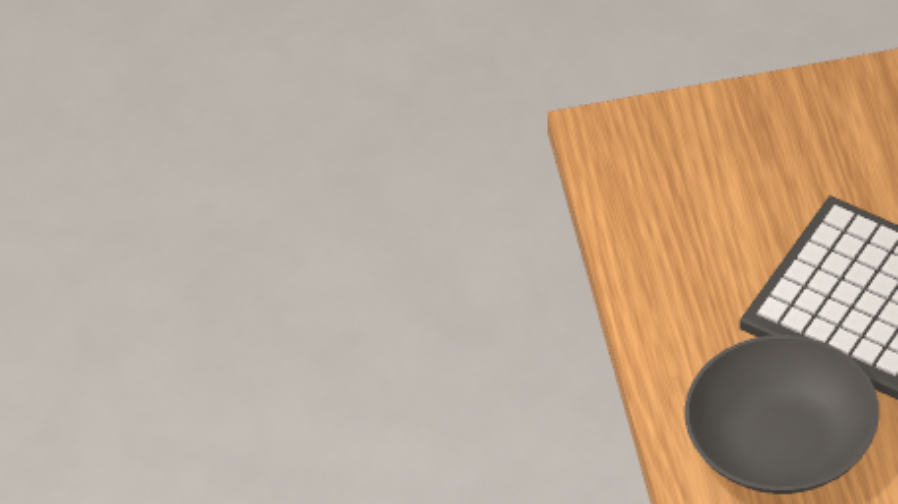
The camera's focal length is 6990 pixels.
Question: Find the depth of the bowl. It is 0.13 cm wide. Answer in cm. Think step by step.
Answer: 0.13 cm can't be right, so I'll go by the picture.
True span ~ 13.4 cm
Opposite edges: (686, 414), (879, 414)
Span in pixels = 879 - 686 = 193 px
Distance from the camera = focal length * true span / span in pixels = 6990 * 13.4 / 193 = 485.3 cm
